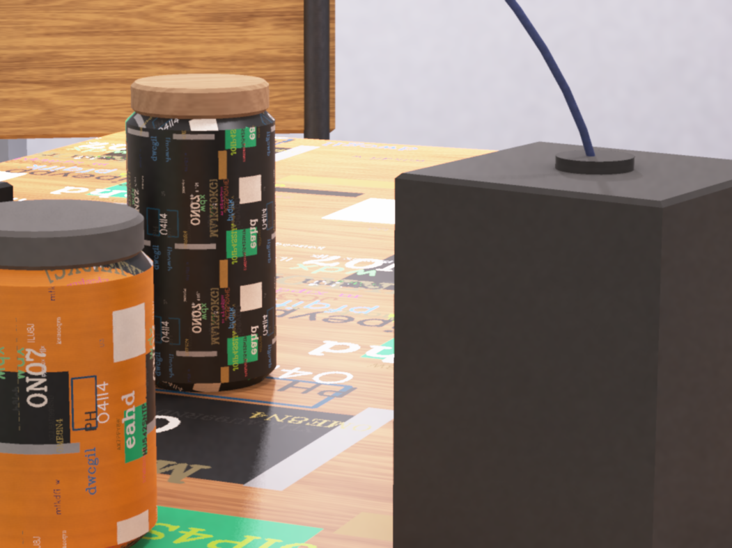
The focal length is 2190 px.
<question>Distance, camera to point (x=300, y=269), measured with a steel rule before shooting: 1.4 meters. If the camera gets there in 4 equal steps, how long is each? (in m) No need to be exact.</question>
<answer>0.35 meters</answer>
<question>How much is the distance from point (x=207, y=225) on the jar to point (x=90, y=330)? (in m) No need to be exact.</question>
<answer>0.26 meters</answer>
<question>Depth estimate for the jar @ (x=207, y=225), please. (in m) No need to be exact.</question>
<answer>1.07 meters</answer>
